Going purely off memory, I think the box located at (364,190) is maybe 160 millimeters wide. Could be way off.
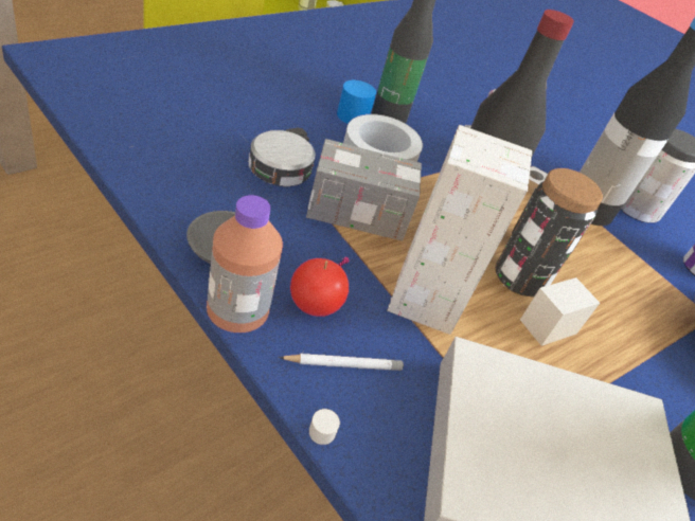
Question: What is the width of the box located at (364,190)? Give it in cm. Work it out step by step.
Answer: Depth ~ 71.6 cm
Opposite edges: (315, 178), (417, 203)
Size in pixels = sqrt((417 - 315)**2 + (203 - 178)**2) = 105 px
Focal length ~ 610 px
True size = depth * size in pixels / focal length = 71.6 * 105 / 610 = 12.3 cm
